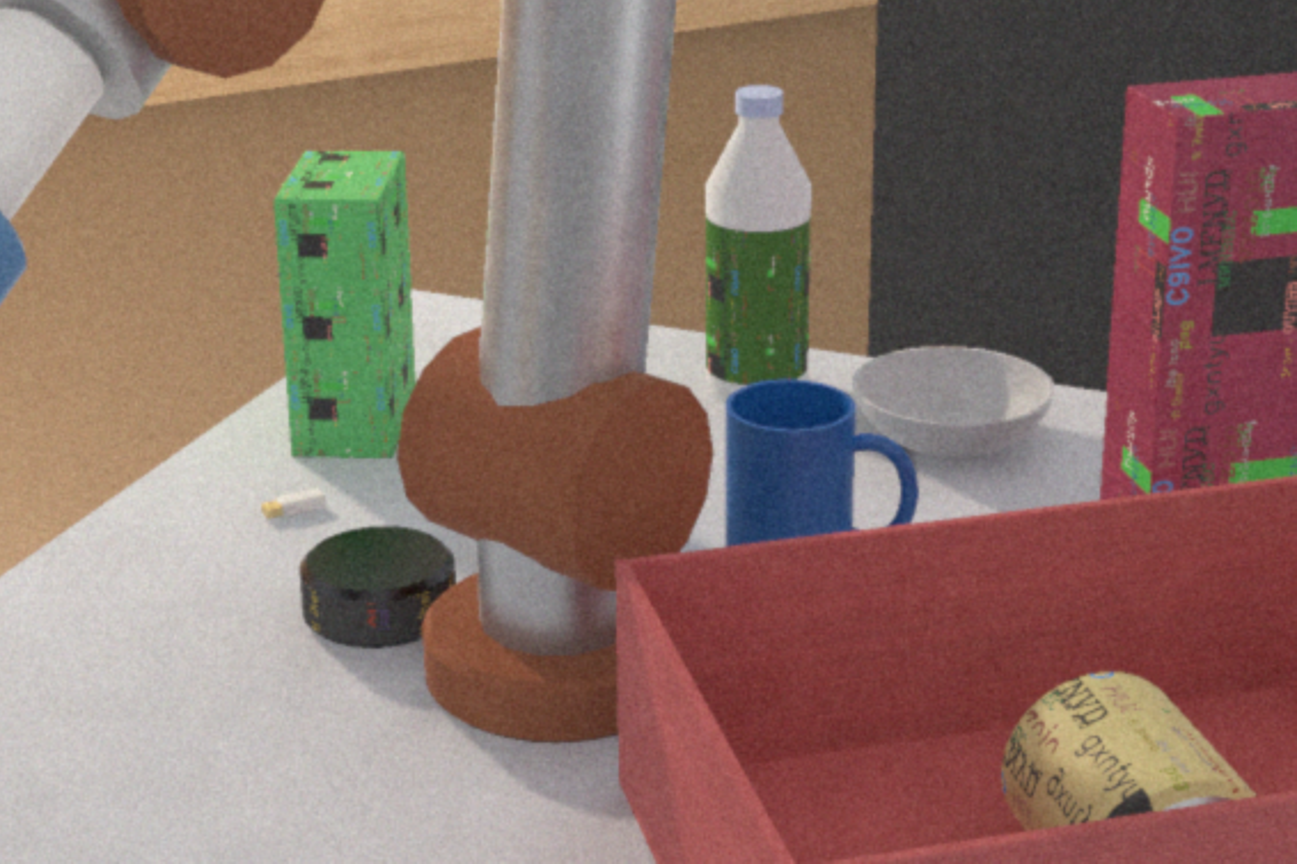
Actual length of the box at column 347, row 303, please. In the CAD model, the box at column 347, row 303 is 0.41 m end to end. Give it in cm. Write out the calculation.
True size: about 41.0 cm (from the question)
No estimate is needed, so the answer is 41.0 cm.
